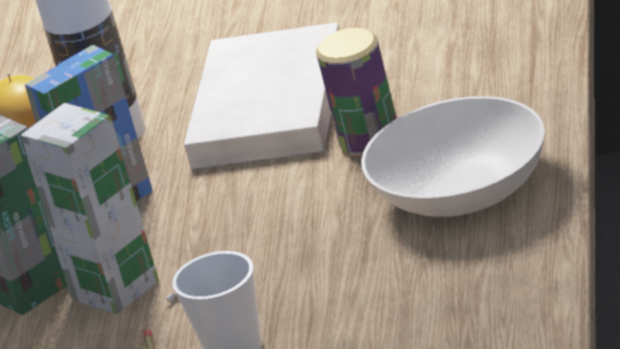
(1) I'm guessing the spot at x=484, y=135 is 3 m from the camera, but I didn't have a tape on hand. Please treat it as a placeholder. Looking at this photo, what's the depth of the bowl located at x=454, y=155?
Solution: 3.39 m
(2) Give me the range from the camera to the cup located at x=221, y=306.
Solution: 3.12 m
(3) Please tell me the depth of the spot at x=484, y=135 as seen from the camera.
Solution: 3.38 m
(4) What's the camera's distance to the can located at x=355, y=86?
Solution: 3.39 m
